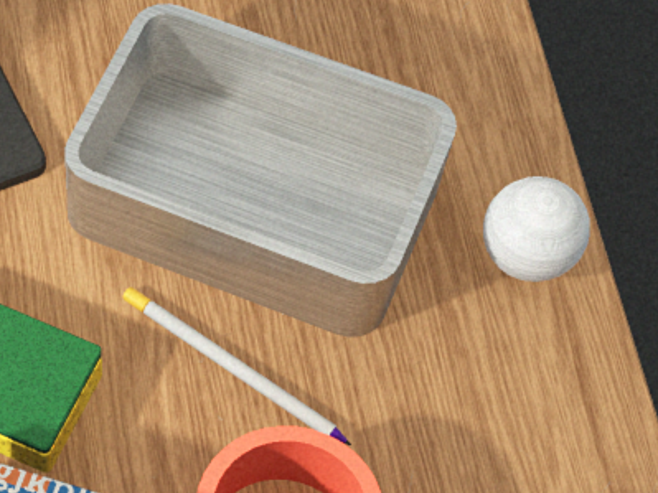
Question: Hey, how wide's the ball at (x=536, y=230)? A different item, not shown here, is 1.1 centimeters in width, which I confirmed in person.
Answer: 5.5 centimeters

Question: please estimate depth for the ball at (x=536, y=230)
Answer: 91.5 centimeters

